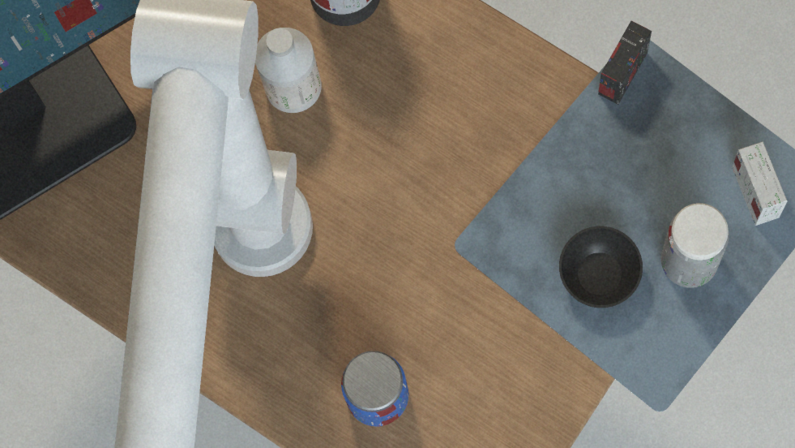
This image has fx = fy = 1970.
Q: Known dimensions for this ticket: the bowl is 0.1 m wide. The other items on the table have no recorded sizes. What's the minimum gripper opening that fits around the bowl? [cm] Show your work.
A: Actual size = 10.0 cm (your figure)
No estimate is needed, so the answer is 10.0 cm.
